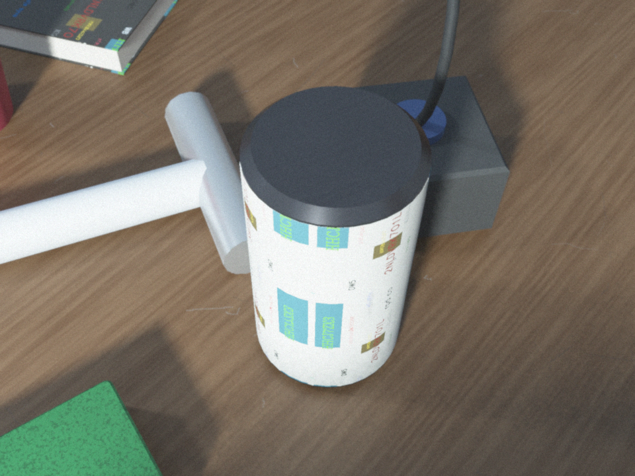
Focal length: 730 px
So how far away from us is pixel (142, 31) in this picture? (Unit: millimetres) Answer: 466
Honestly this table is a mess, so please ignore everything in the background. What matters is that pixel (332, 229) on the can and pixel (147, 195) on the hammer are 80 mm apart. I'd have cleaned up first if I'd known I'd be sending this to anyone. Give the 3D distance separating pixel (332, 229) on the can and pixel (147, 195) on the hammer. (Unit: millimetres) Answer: 80
